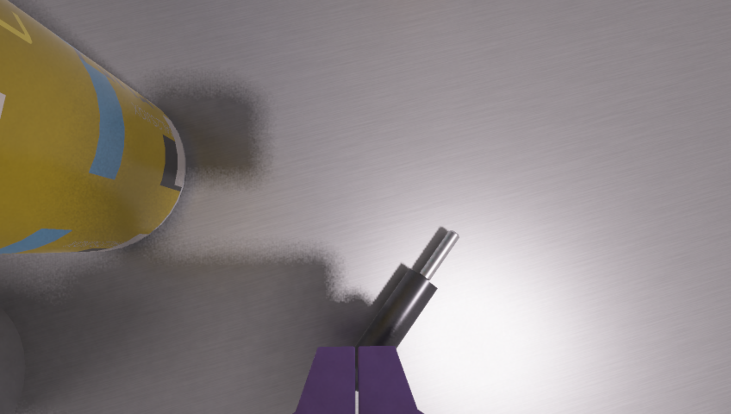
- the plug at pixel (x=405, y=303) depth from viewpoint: 115 mm.
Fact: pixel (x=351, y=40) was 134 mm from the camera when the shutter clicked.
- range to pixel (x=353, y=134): 131 mm.
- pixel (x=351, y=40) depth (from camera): 134 mm.
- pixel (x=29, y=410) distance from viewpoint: 118 mm.
